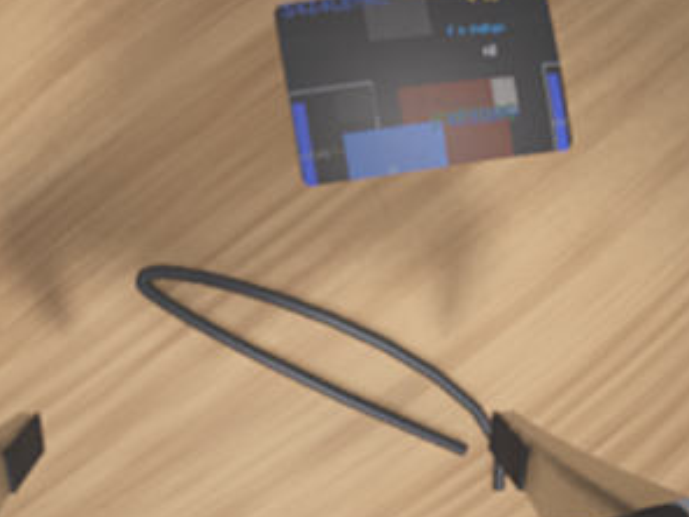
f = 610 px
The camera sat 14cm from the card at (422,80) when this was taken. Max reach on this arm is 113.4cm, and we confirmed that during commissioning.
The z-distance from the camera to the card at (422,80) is 14cm.
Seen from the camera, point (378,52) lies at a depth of 13.8cm.
